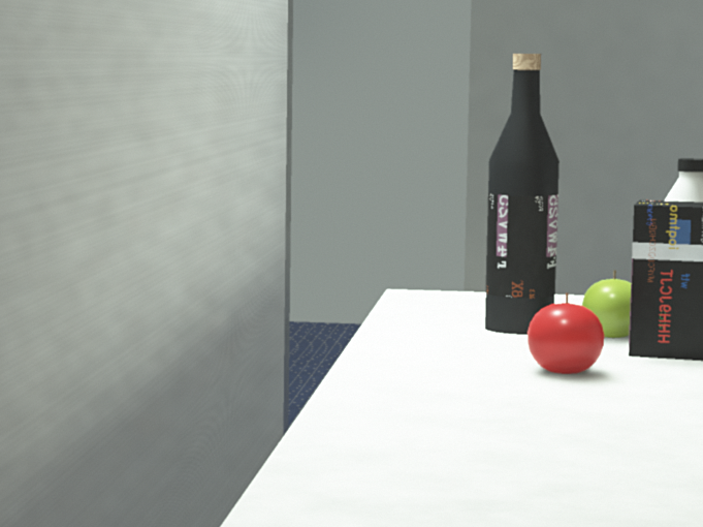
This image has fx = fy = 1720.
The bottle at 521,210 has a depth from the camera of 6.1 feet.
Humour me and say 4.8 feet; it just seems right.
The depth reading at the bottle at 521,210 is 6.1 feet.
